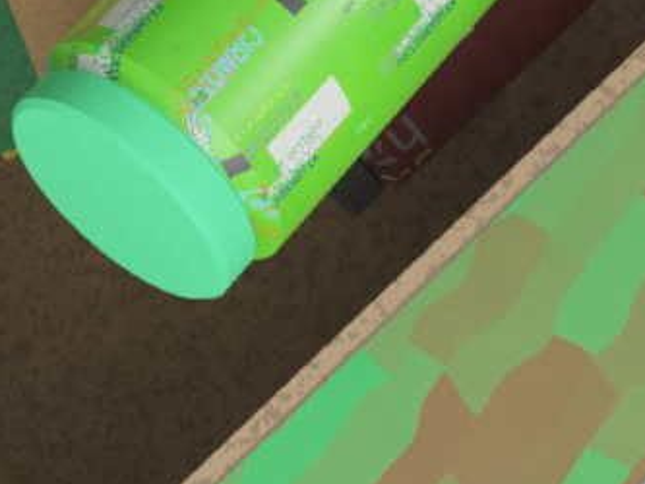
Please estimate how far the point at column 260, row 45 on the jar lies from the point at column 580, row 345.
26.4 cm.

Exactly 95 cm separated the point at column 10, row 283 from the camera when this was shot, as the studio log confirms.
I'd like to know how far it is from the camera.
95 cm.

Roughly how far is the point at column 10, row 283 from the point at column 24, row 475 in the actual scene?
6.6 cm.

